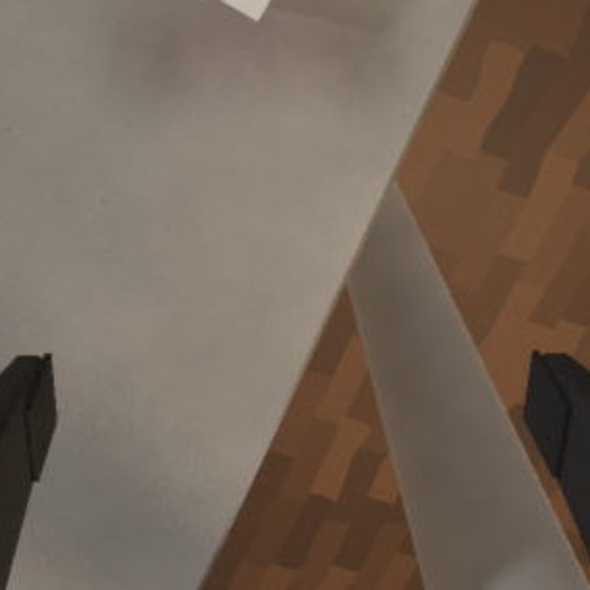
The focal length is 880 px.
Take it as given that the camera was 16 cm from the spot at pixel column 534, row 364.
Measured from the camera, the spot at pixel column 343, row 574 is 157.2 cm away.
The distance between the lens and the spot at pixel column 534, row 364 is 16 cm.
